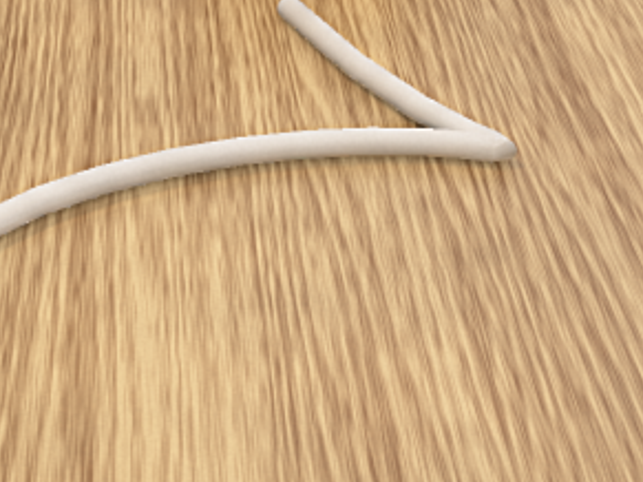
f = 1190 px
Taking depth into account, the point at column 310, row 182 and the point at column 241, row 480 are 8.7cm apart.
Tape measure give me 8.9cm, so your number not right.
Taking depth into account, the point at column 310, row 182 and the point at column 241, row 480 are 8.9cm apart.
